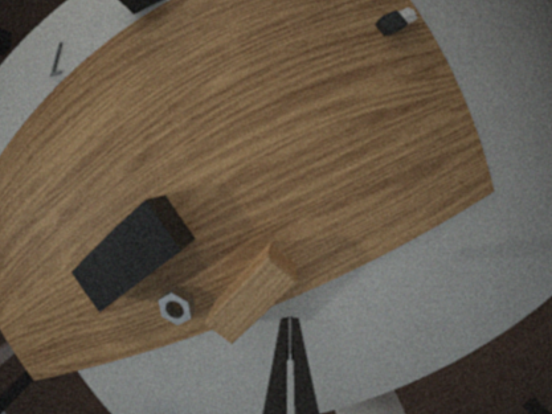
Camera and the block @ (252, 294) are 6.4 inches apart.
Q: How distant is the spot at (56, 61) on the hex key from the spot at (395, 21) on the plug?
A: 12.1 inches.
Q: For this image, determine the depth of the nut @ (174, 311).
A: 7.8 inches.
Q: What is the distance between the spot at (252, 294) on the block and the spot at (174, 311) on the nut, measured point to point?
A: 3.3 inches.
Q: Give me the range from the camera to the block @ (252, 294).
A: 6.4 inches.
